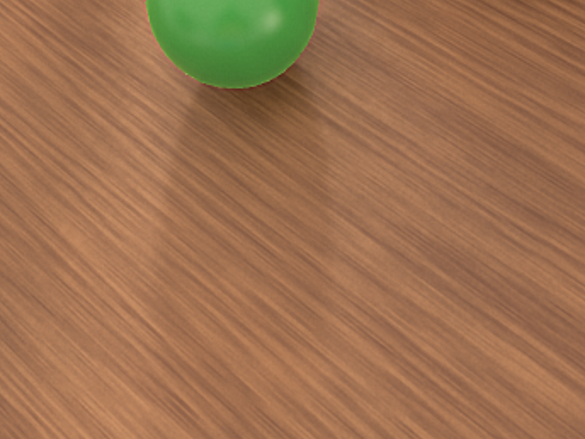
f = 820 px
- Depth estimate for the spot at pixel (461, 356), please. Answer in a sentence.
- It's 0.195 metres away.
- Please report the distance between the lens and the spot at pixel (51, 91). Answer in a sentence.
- It's about 0.244 metres away.
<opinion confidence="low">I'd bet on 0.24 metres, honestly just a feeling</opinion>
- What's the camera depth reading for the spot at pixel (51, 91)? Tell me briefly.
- 0.244 metres from the camera.
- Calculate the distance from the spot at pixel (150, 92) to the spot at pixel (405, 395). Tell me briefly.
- 0.112 metres or so.
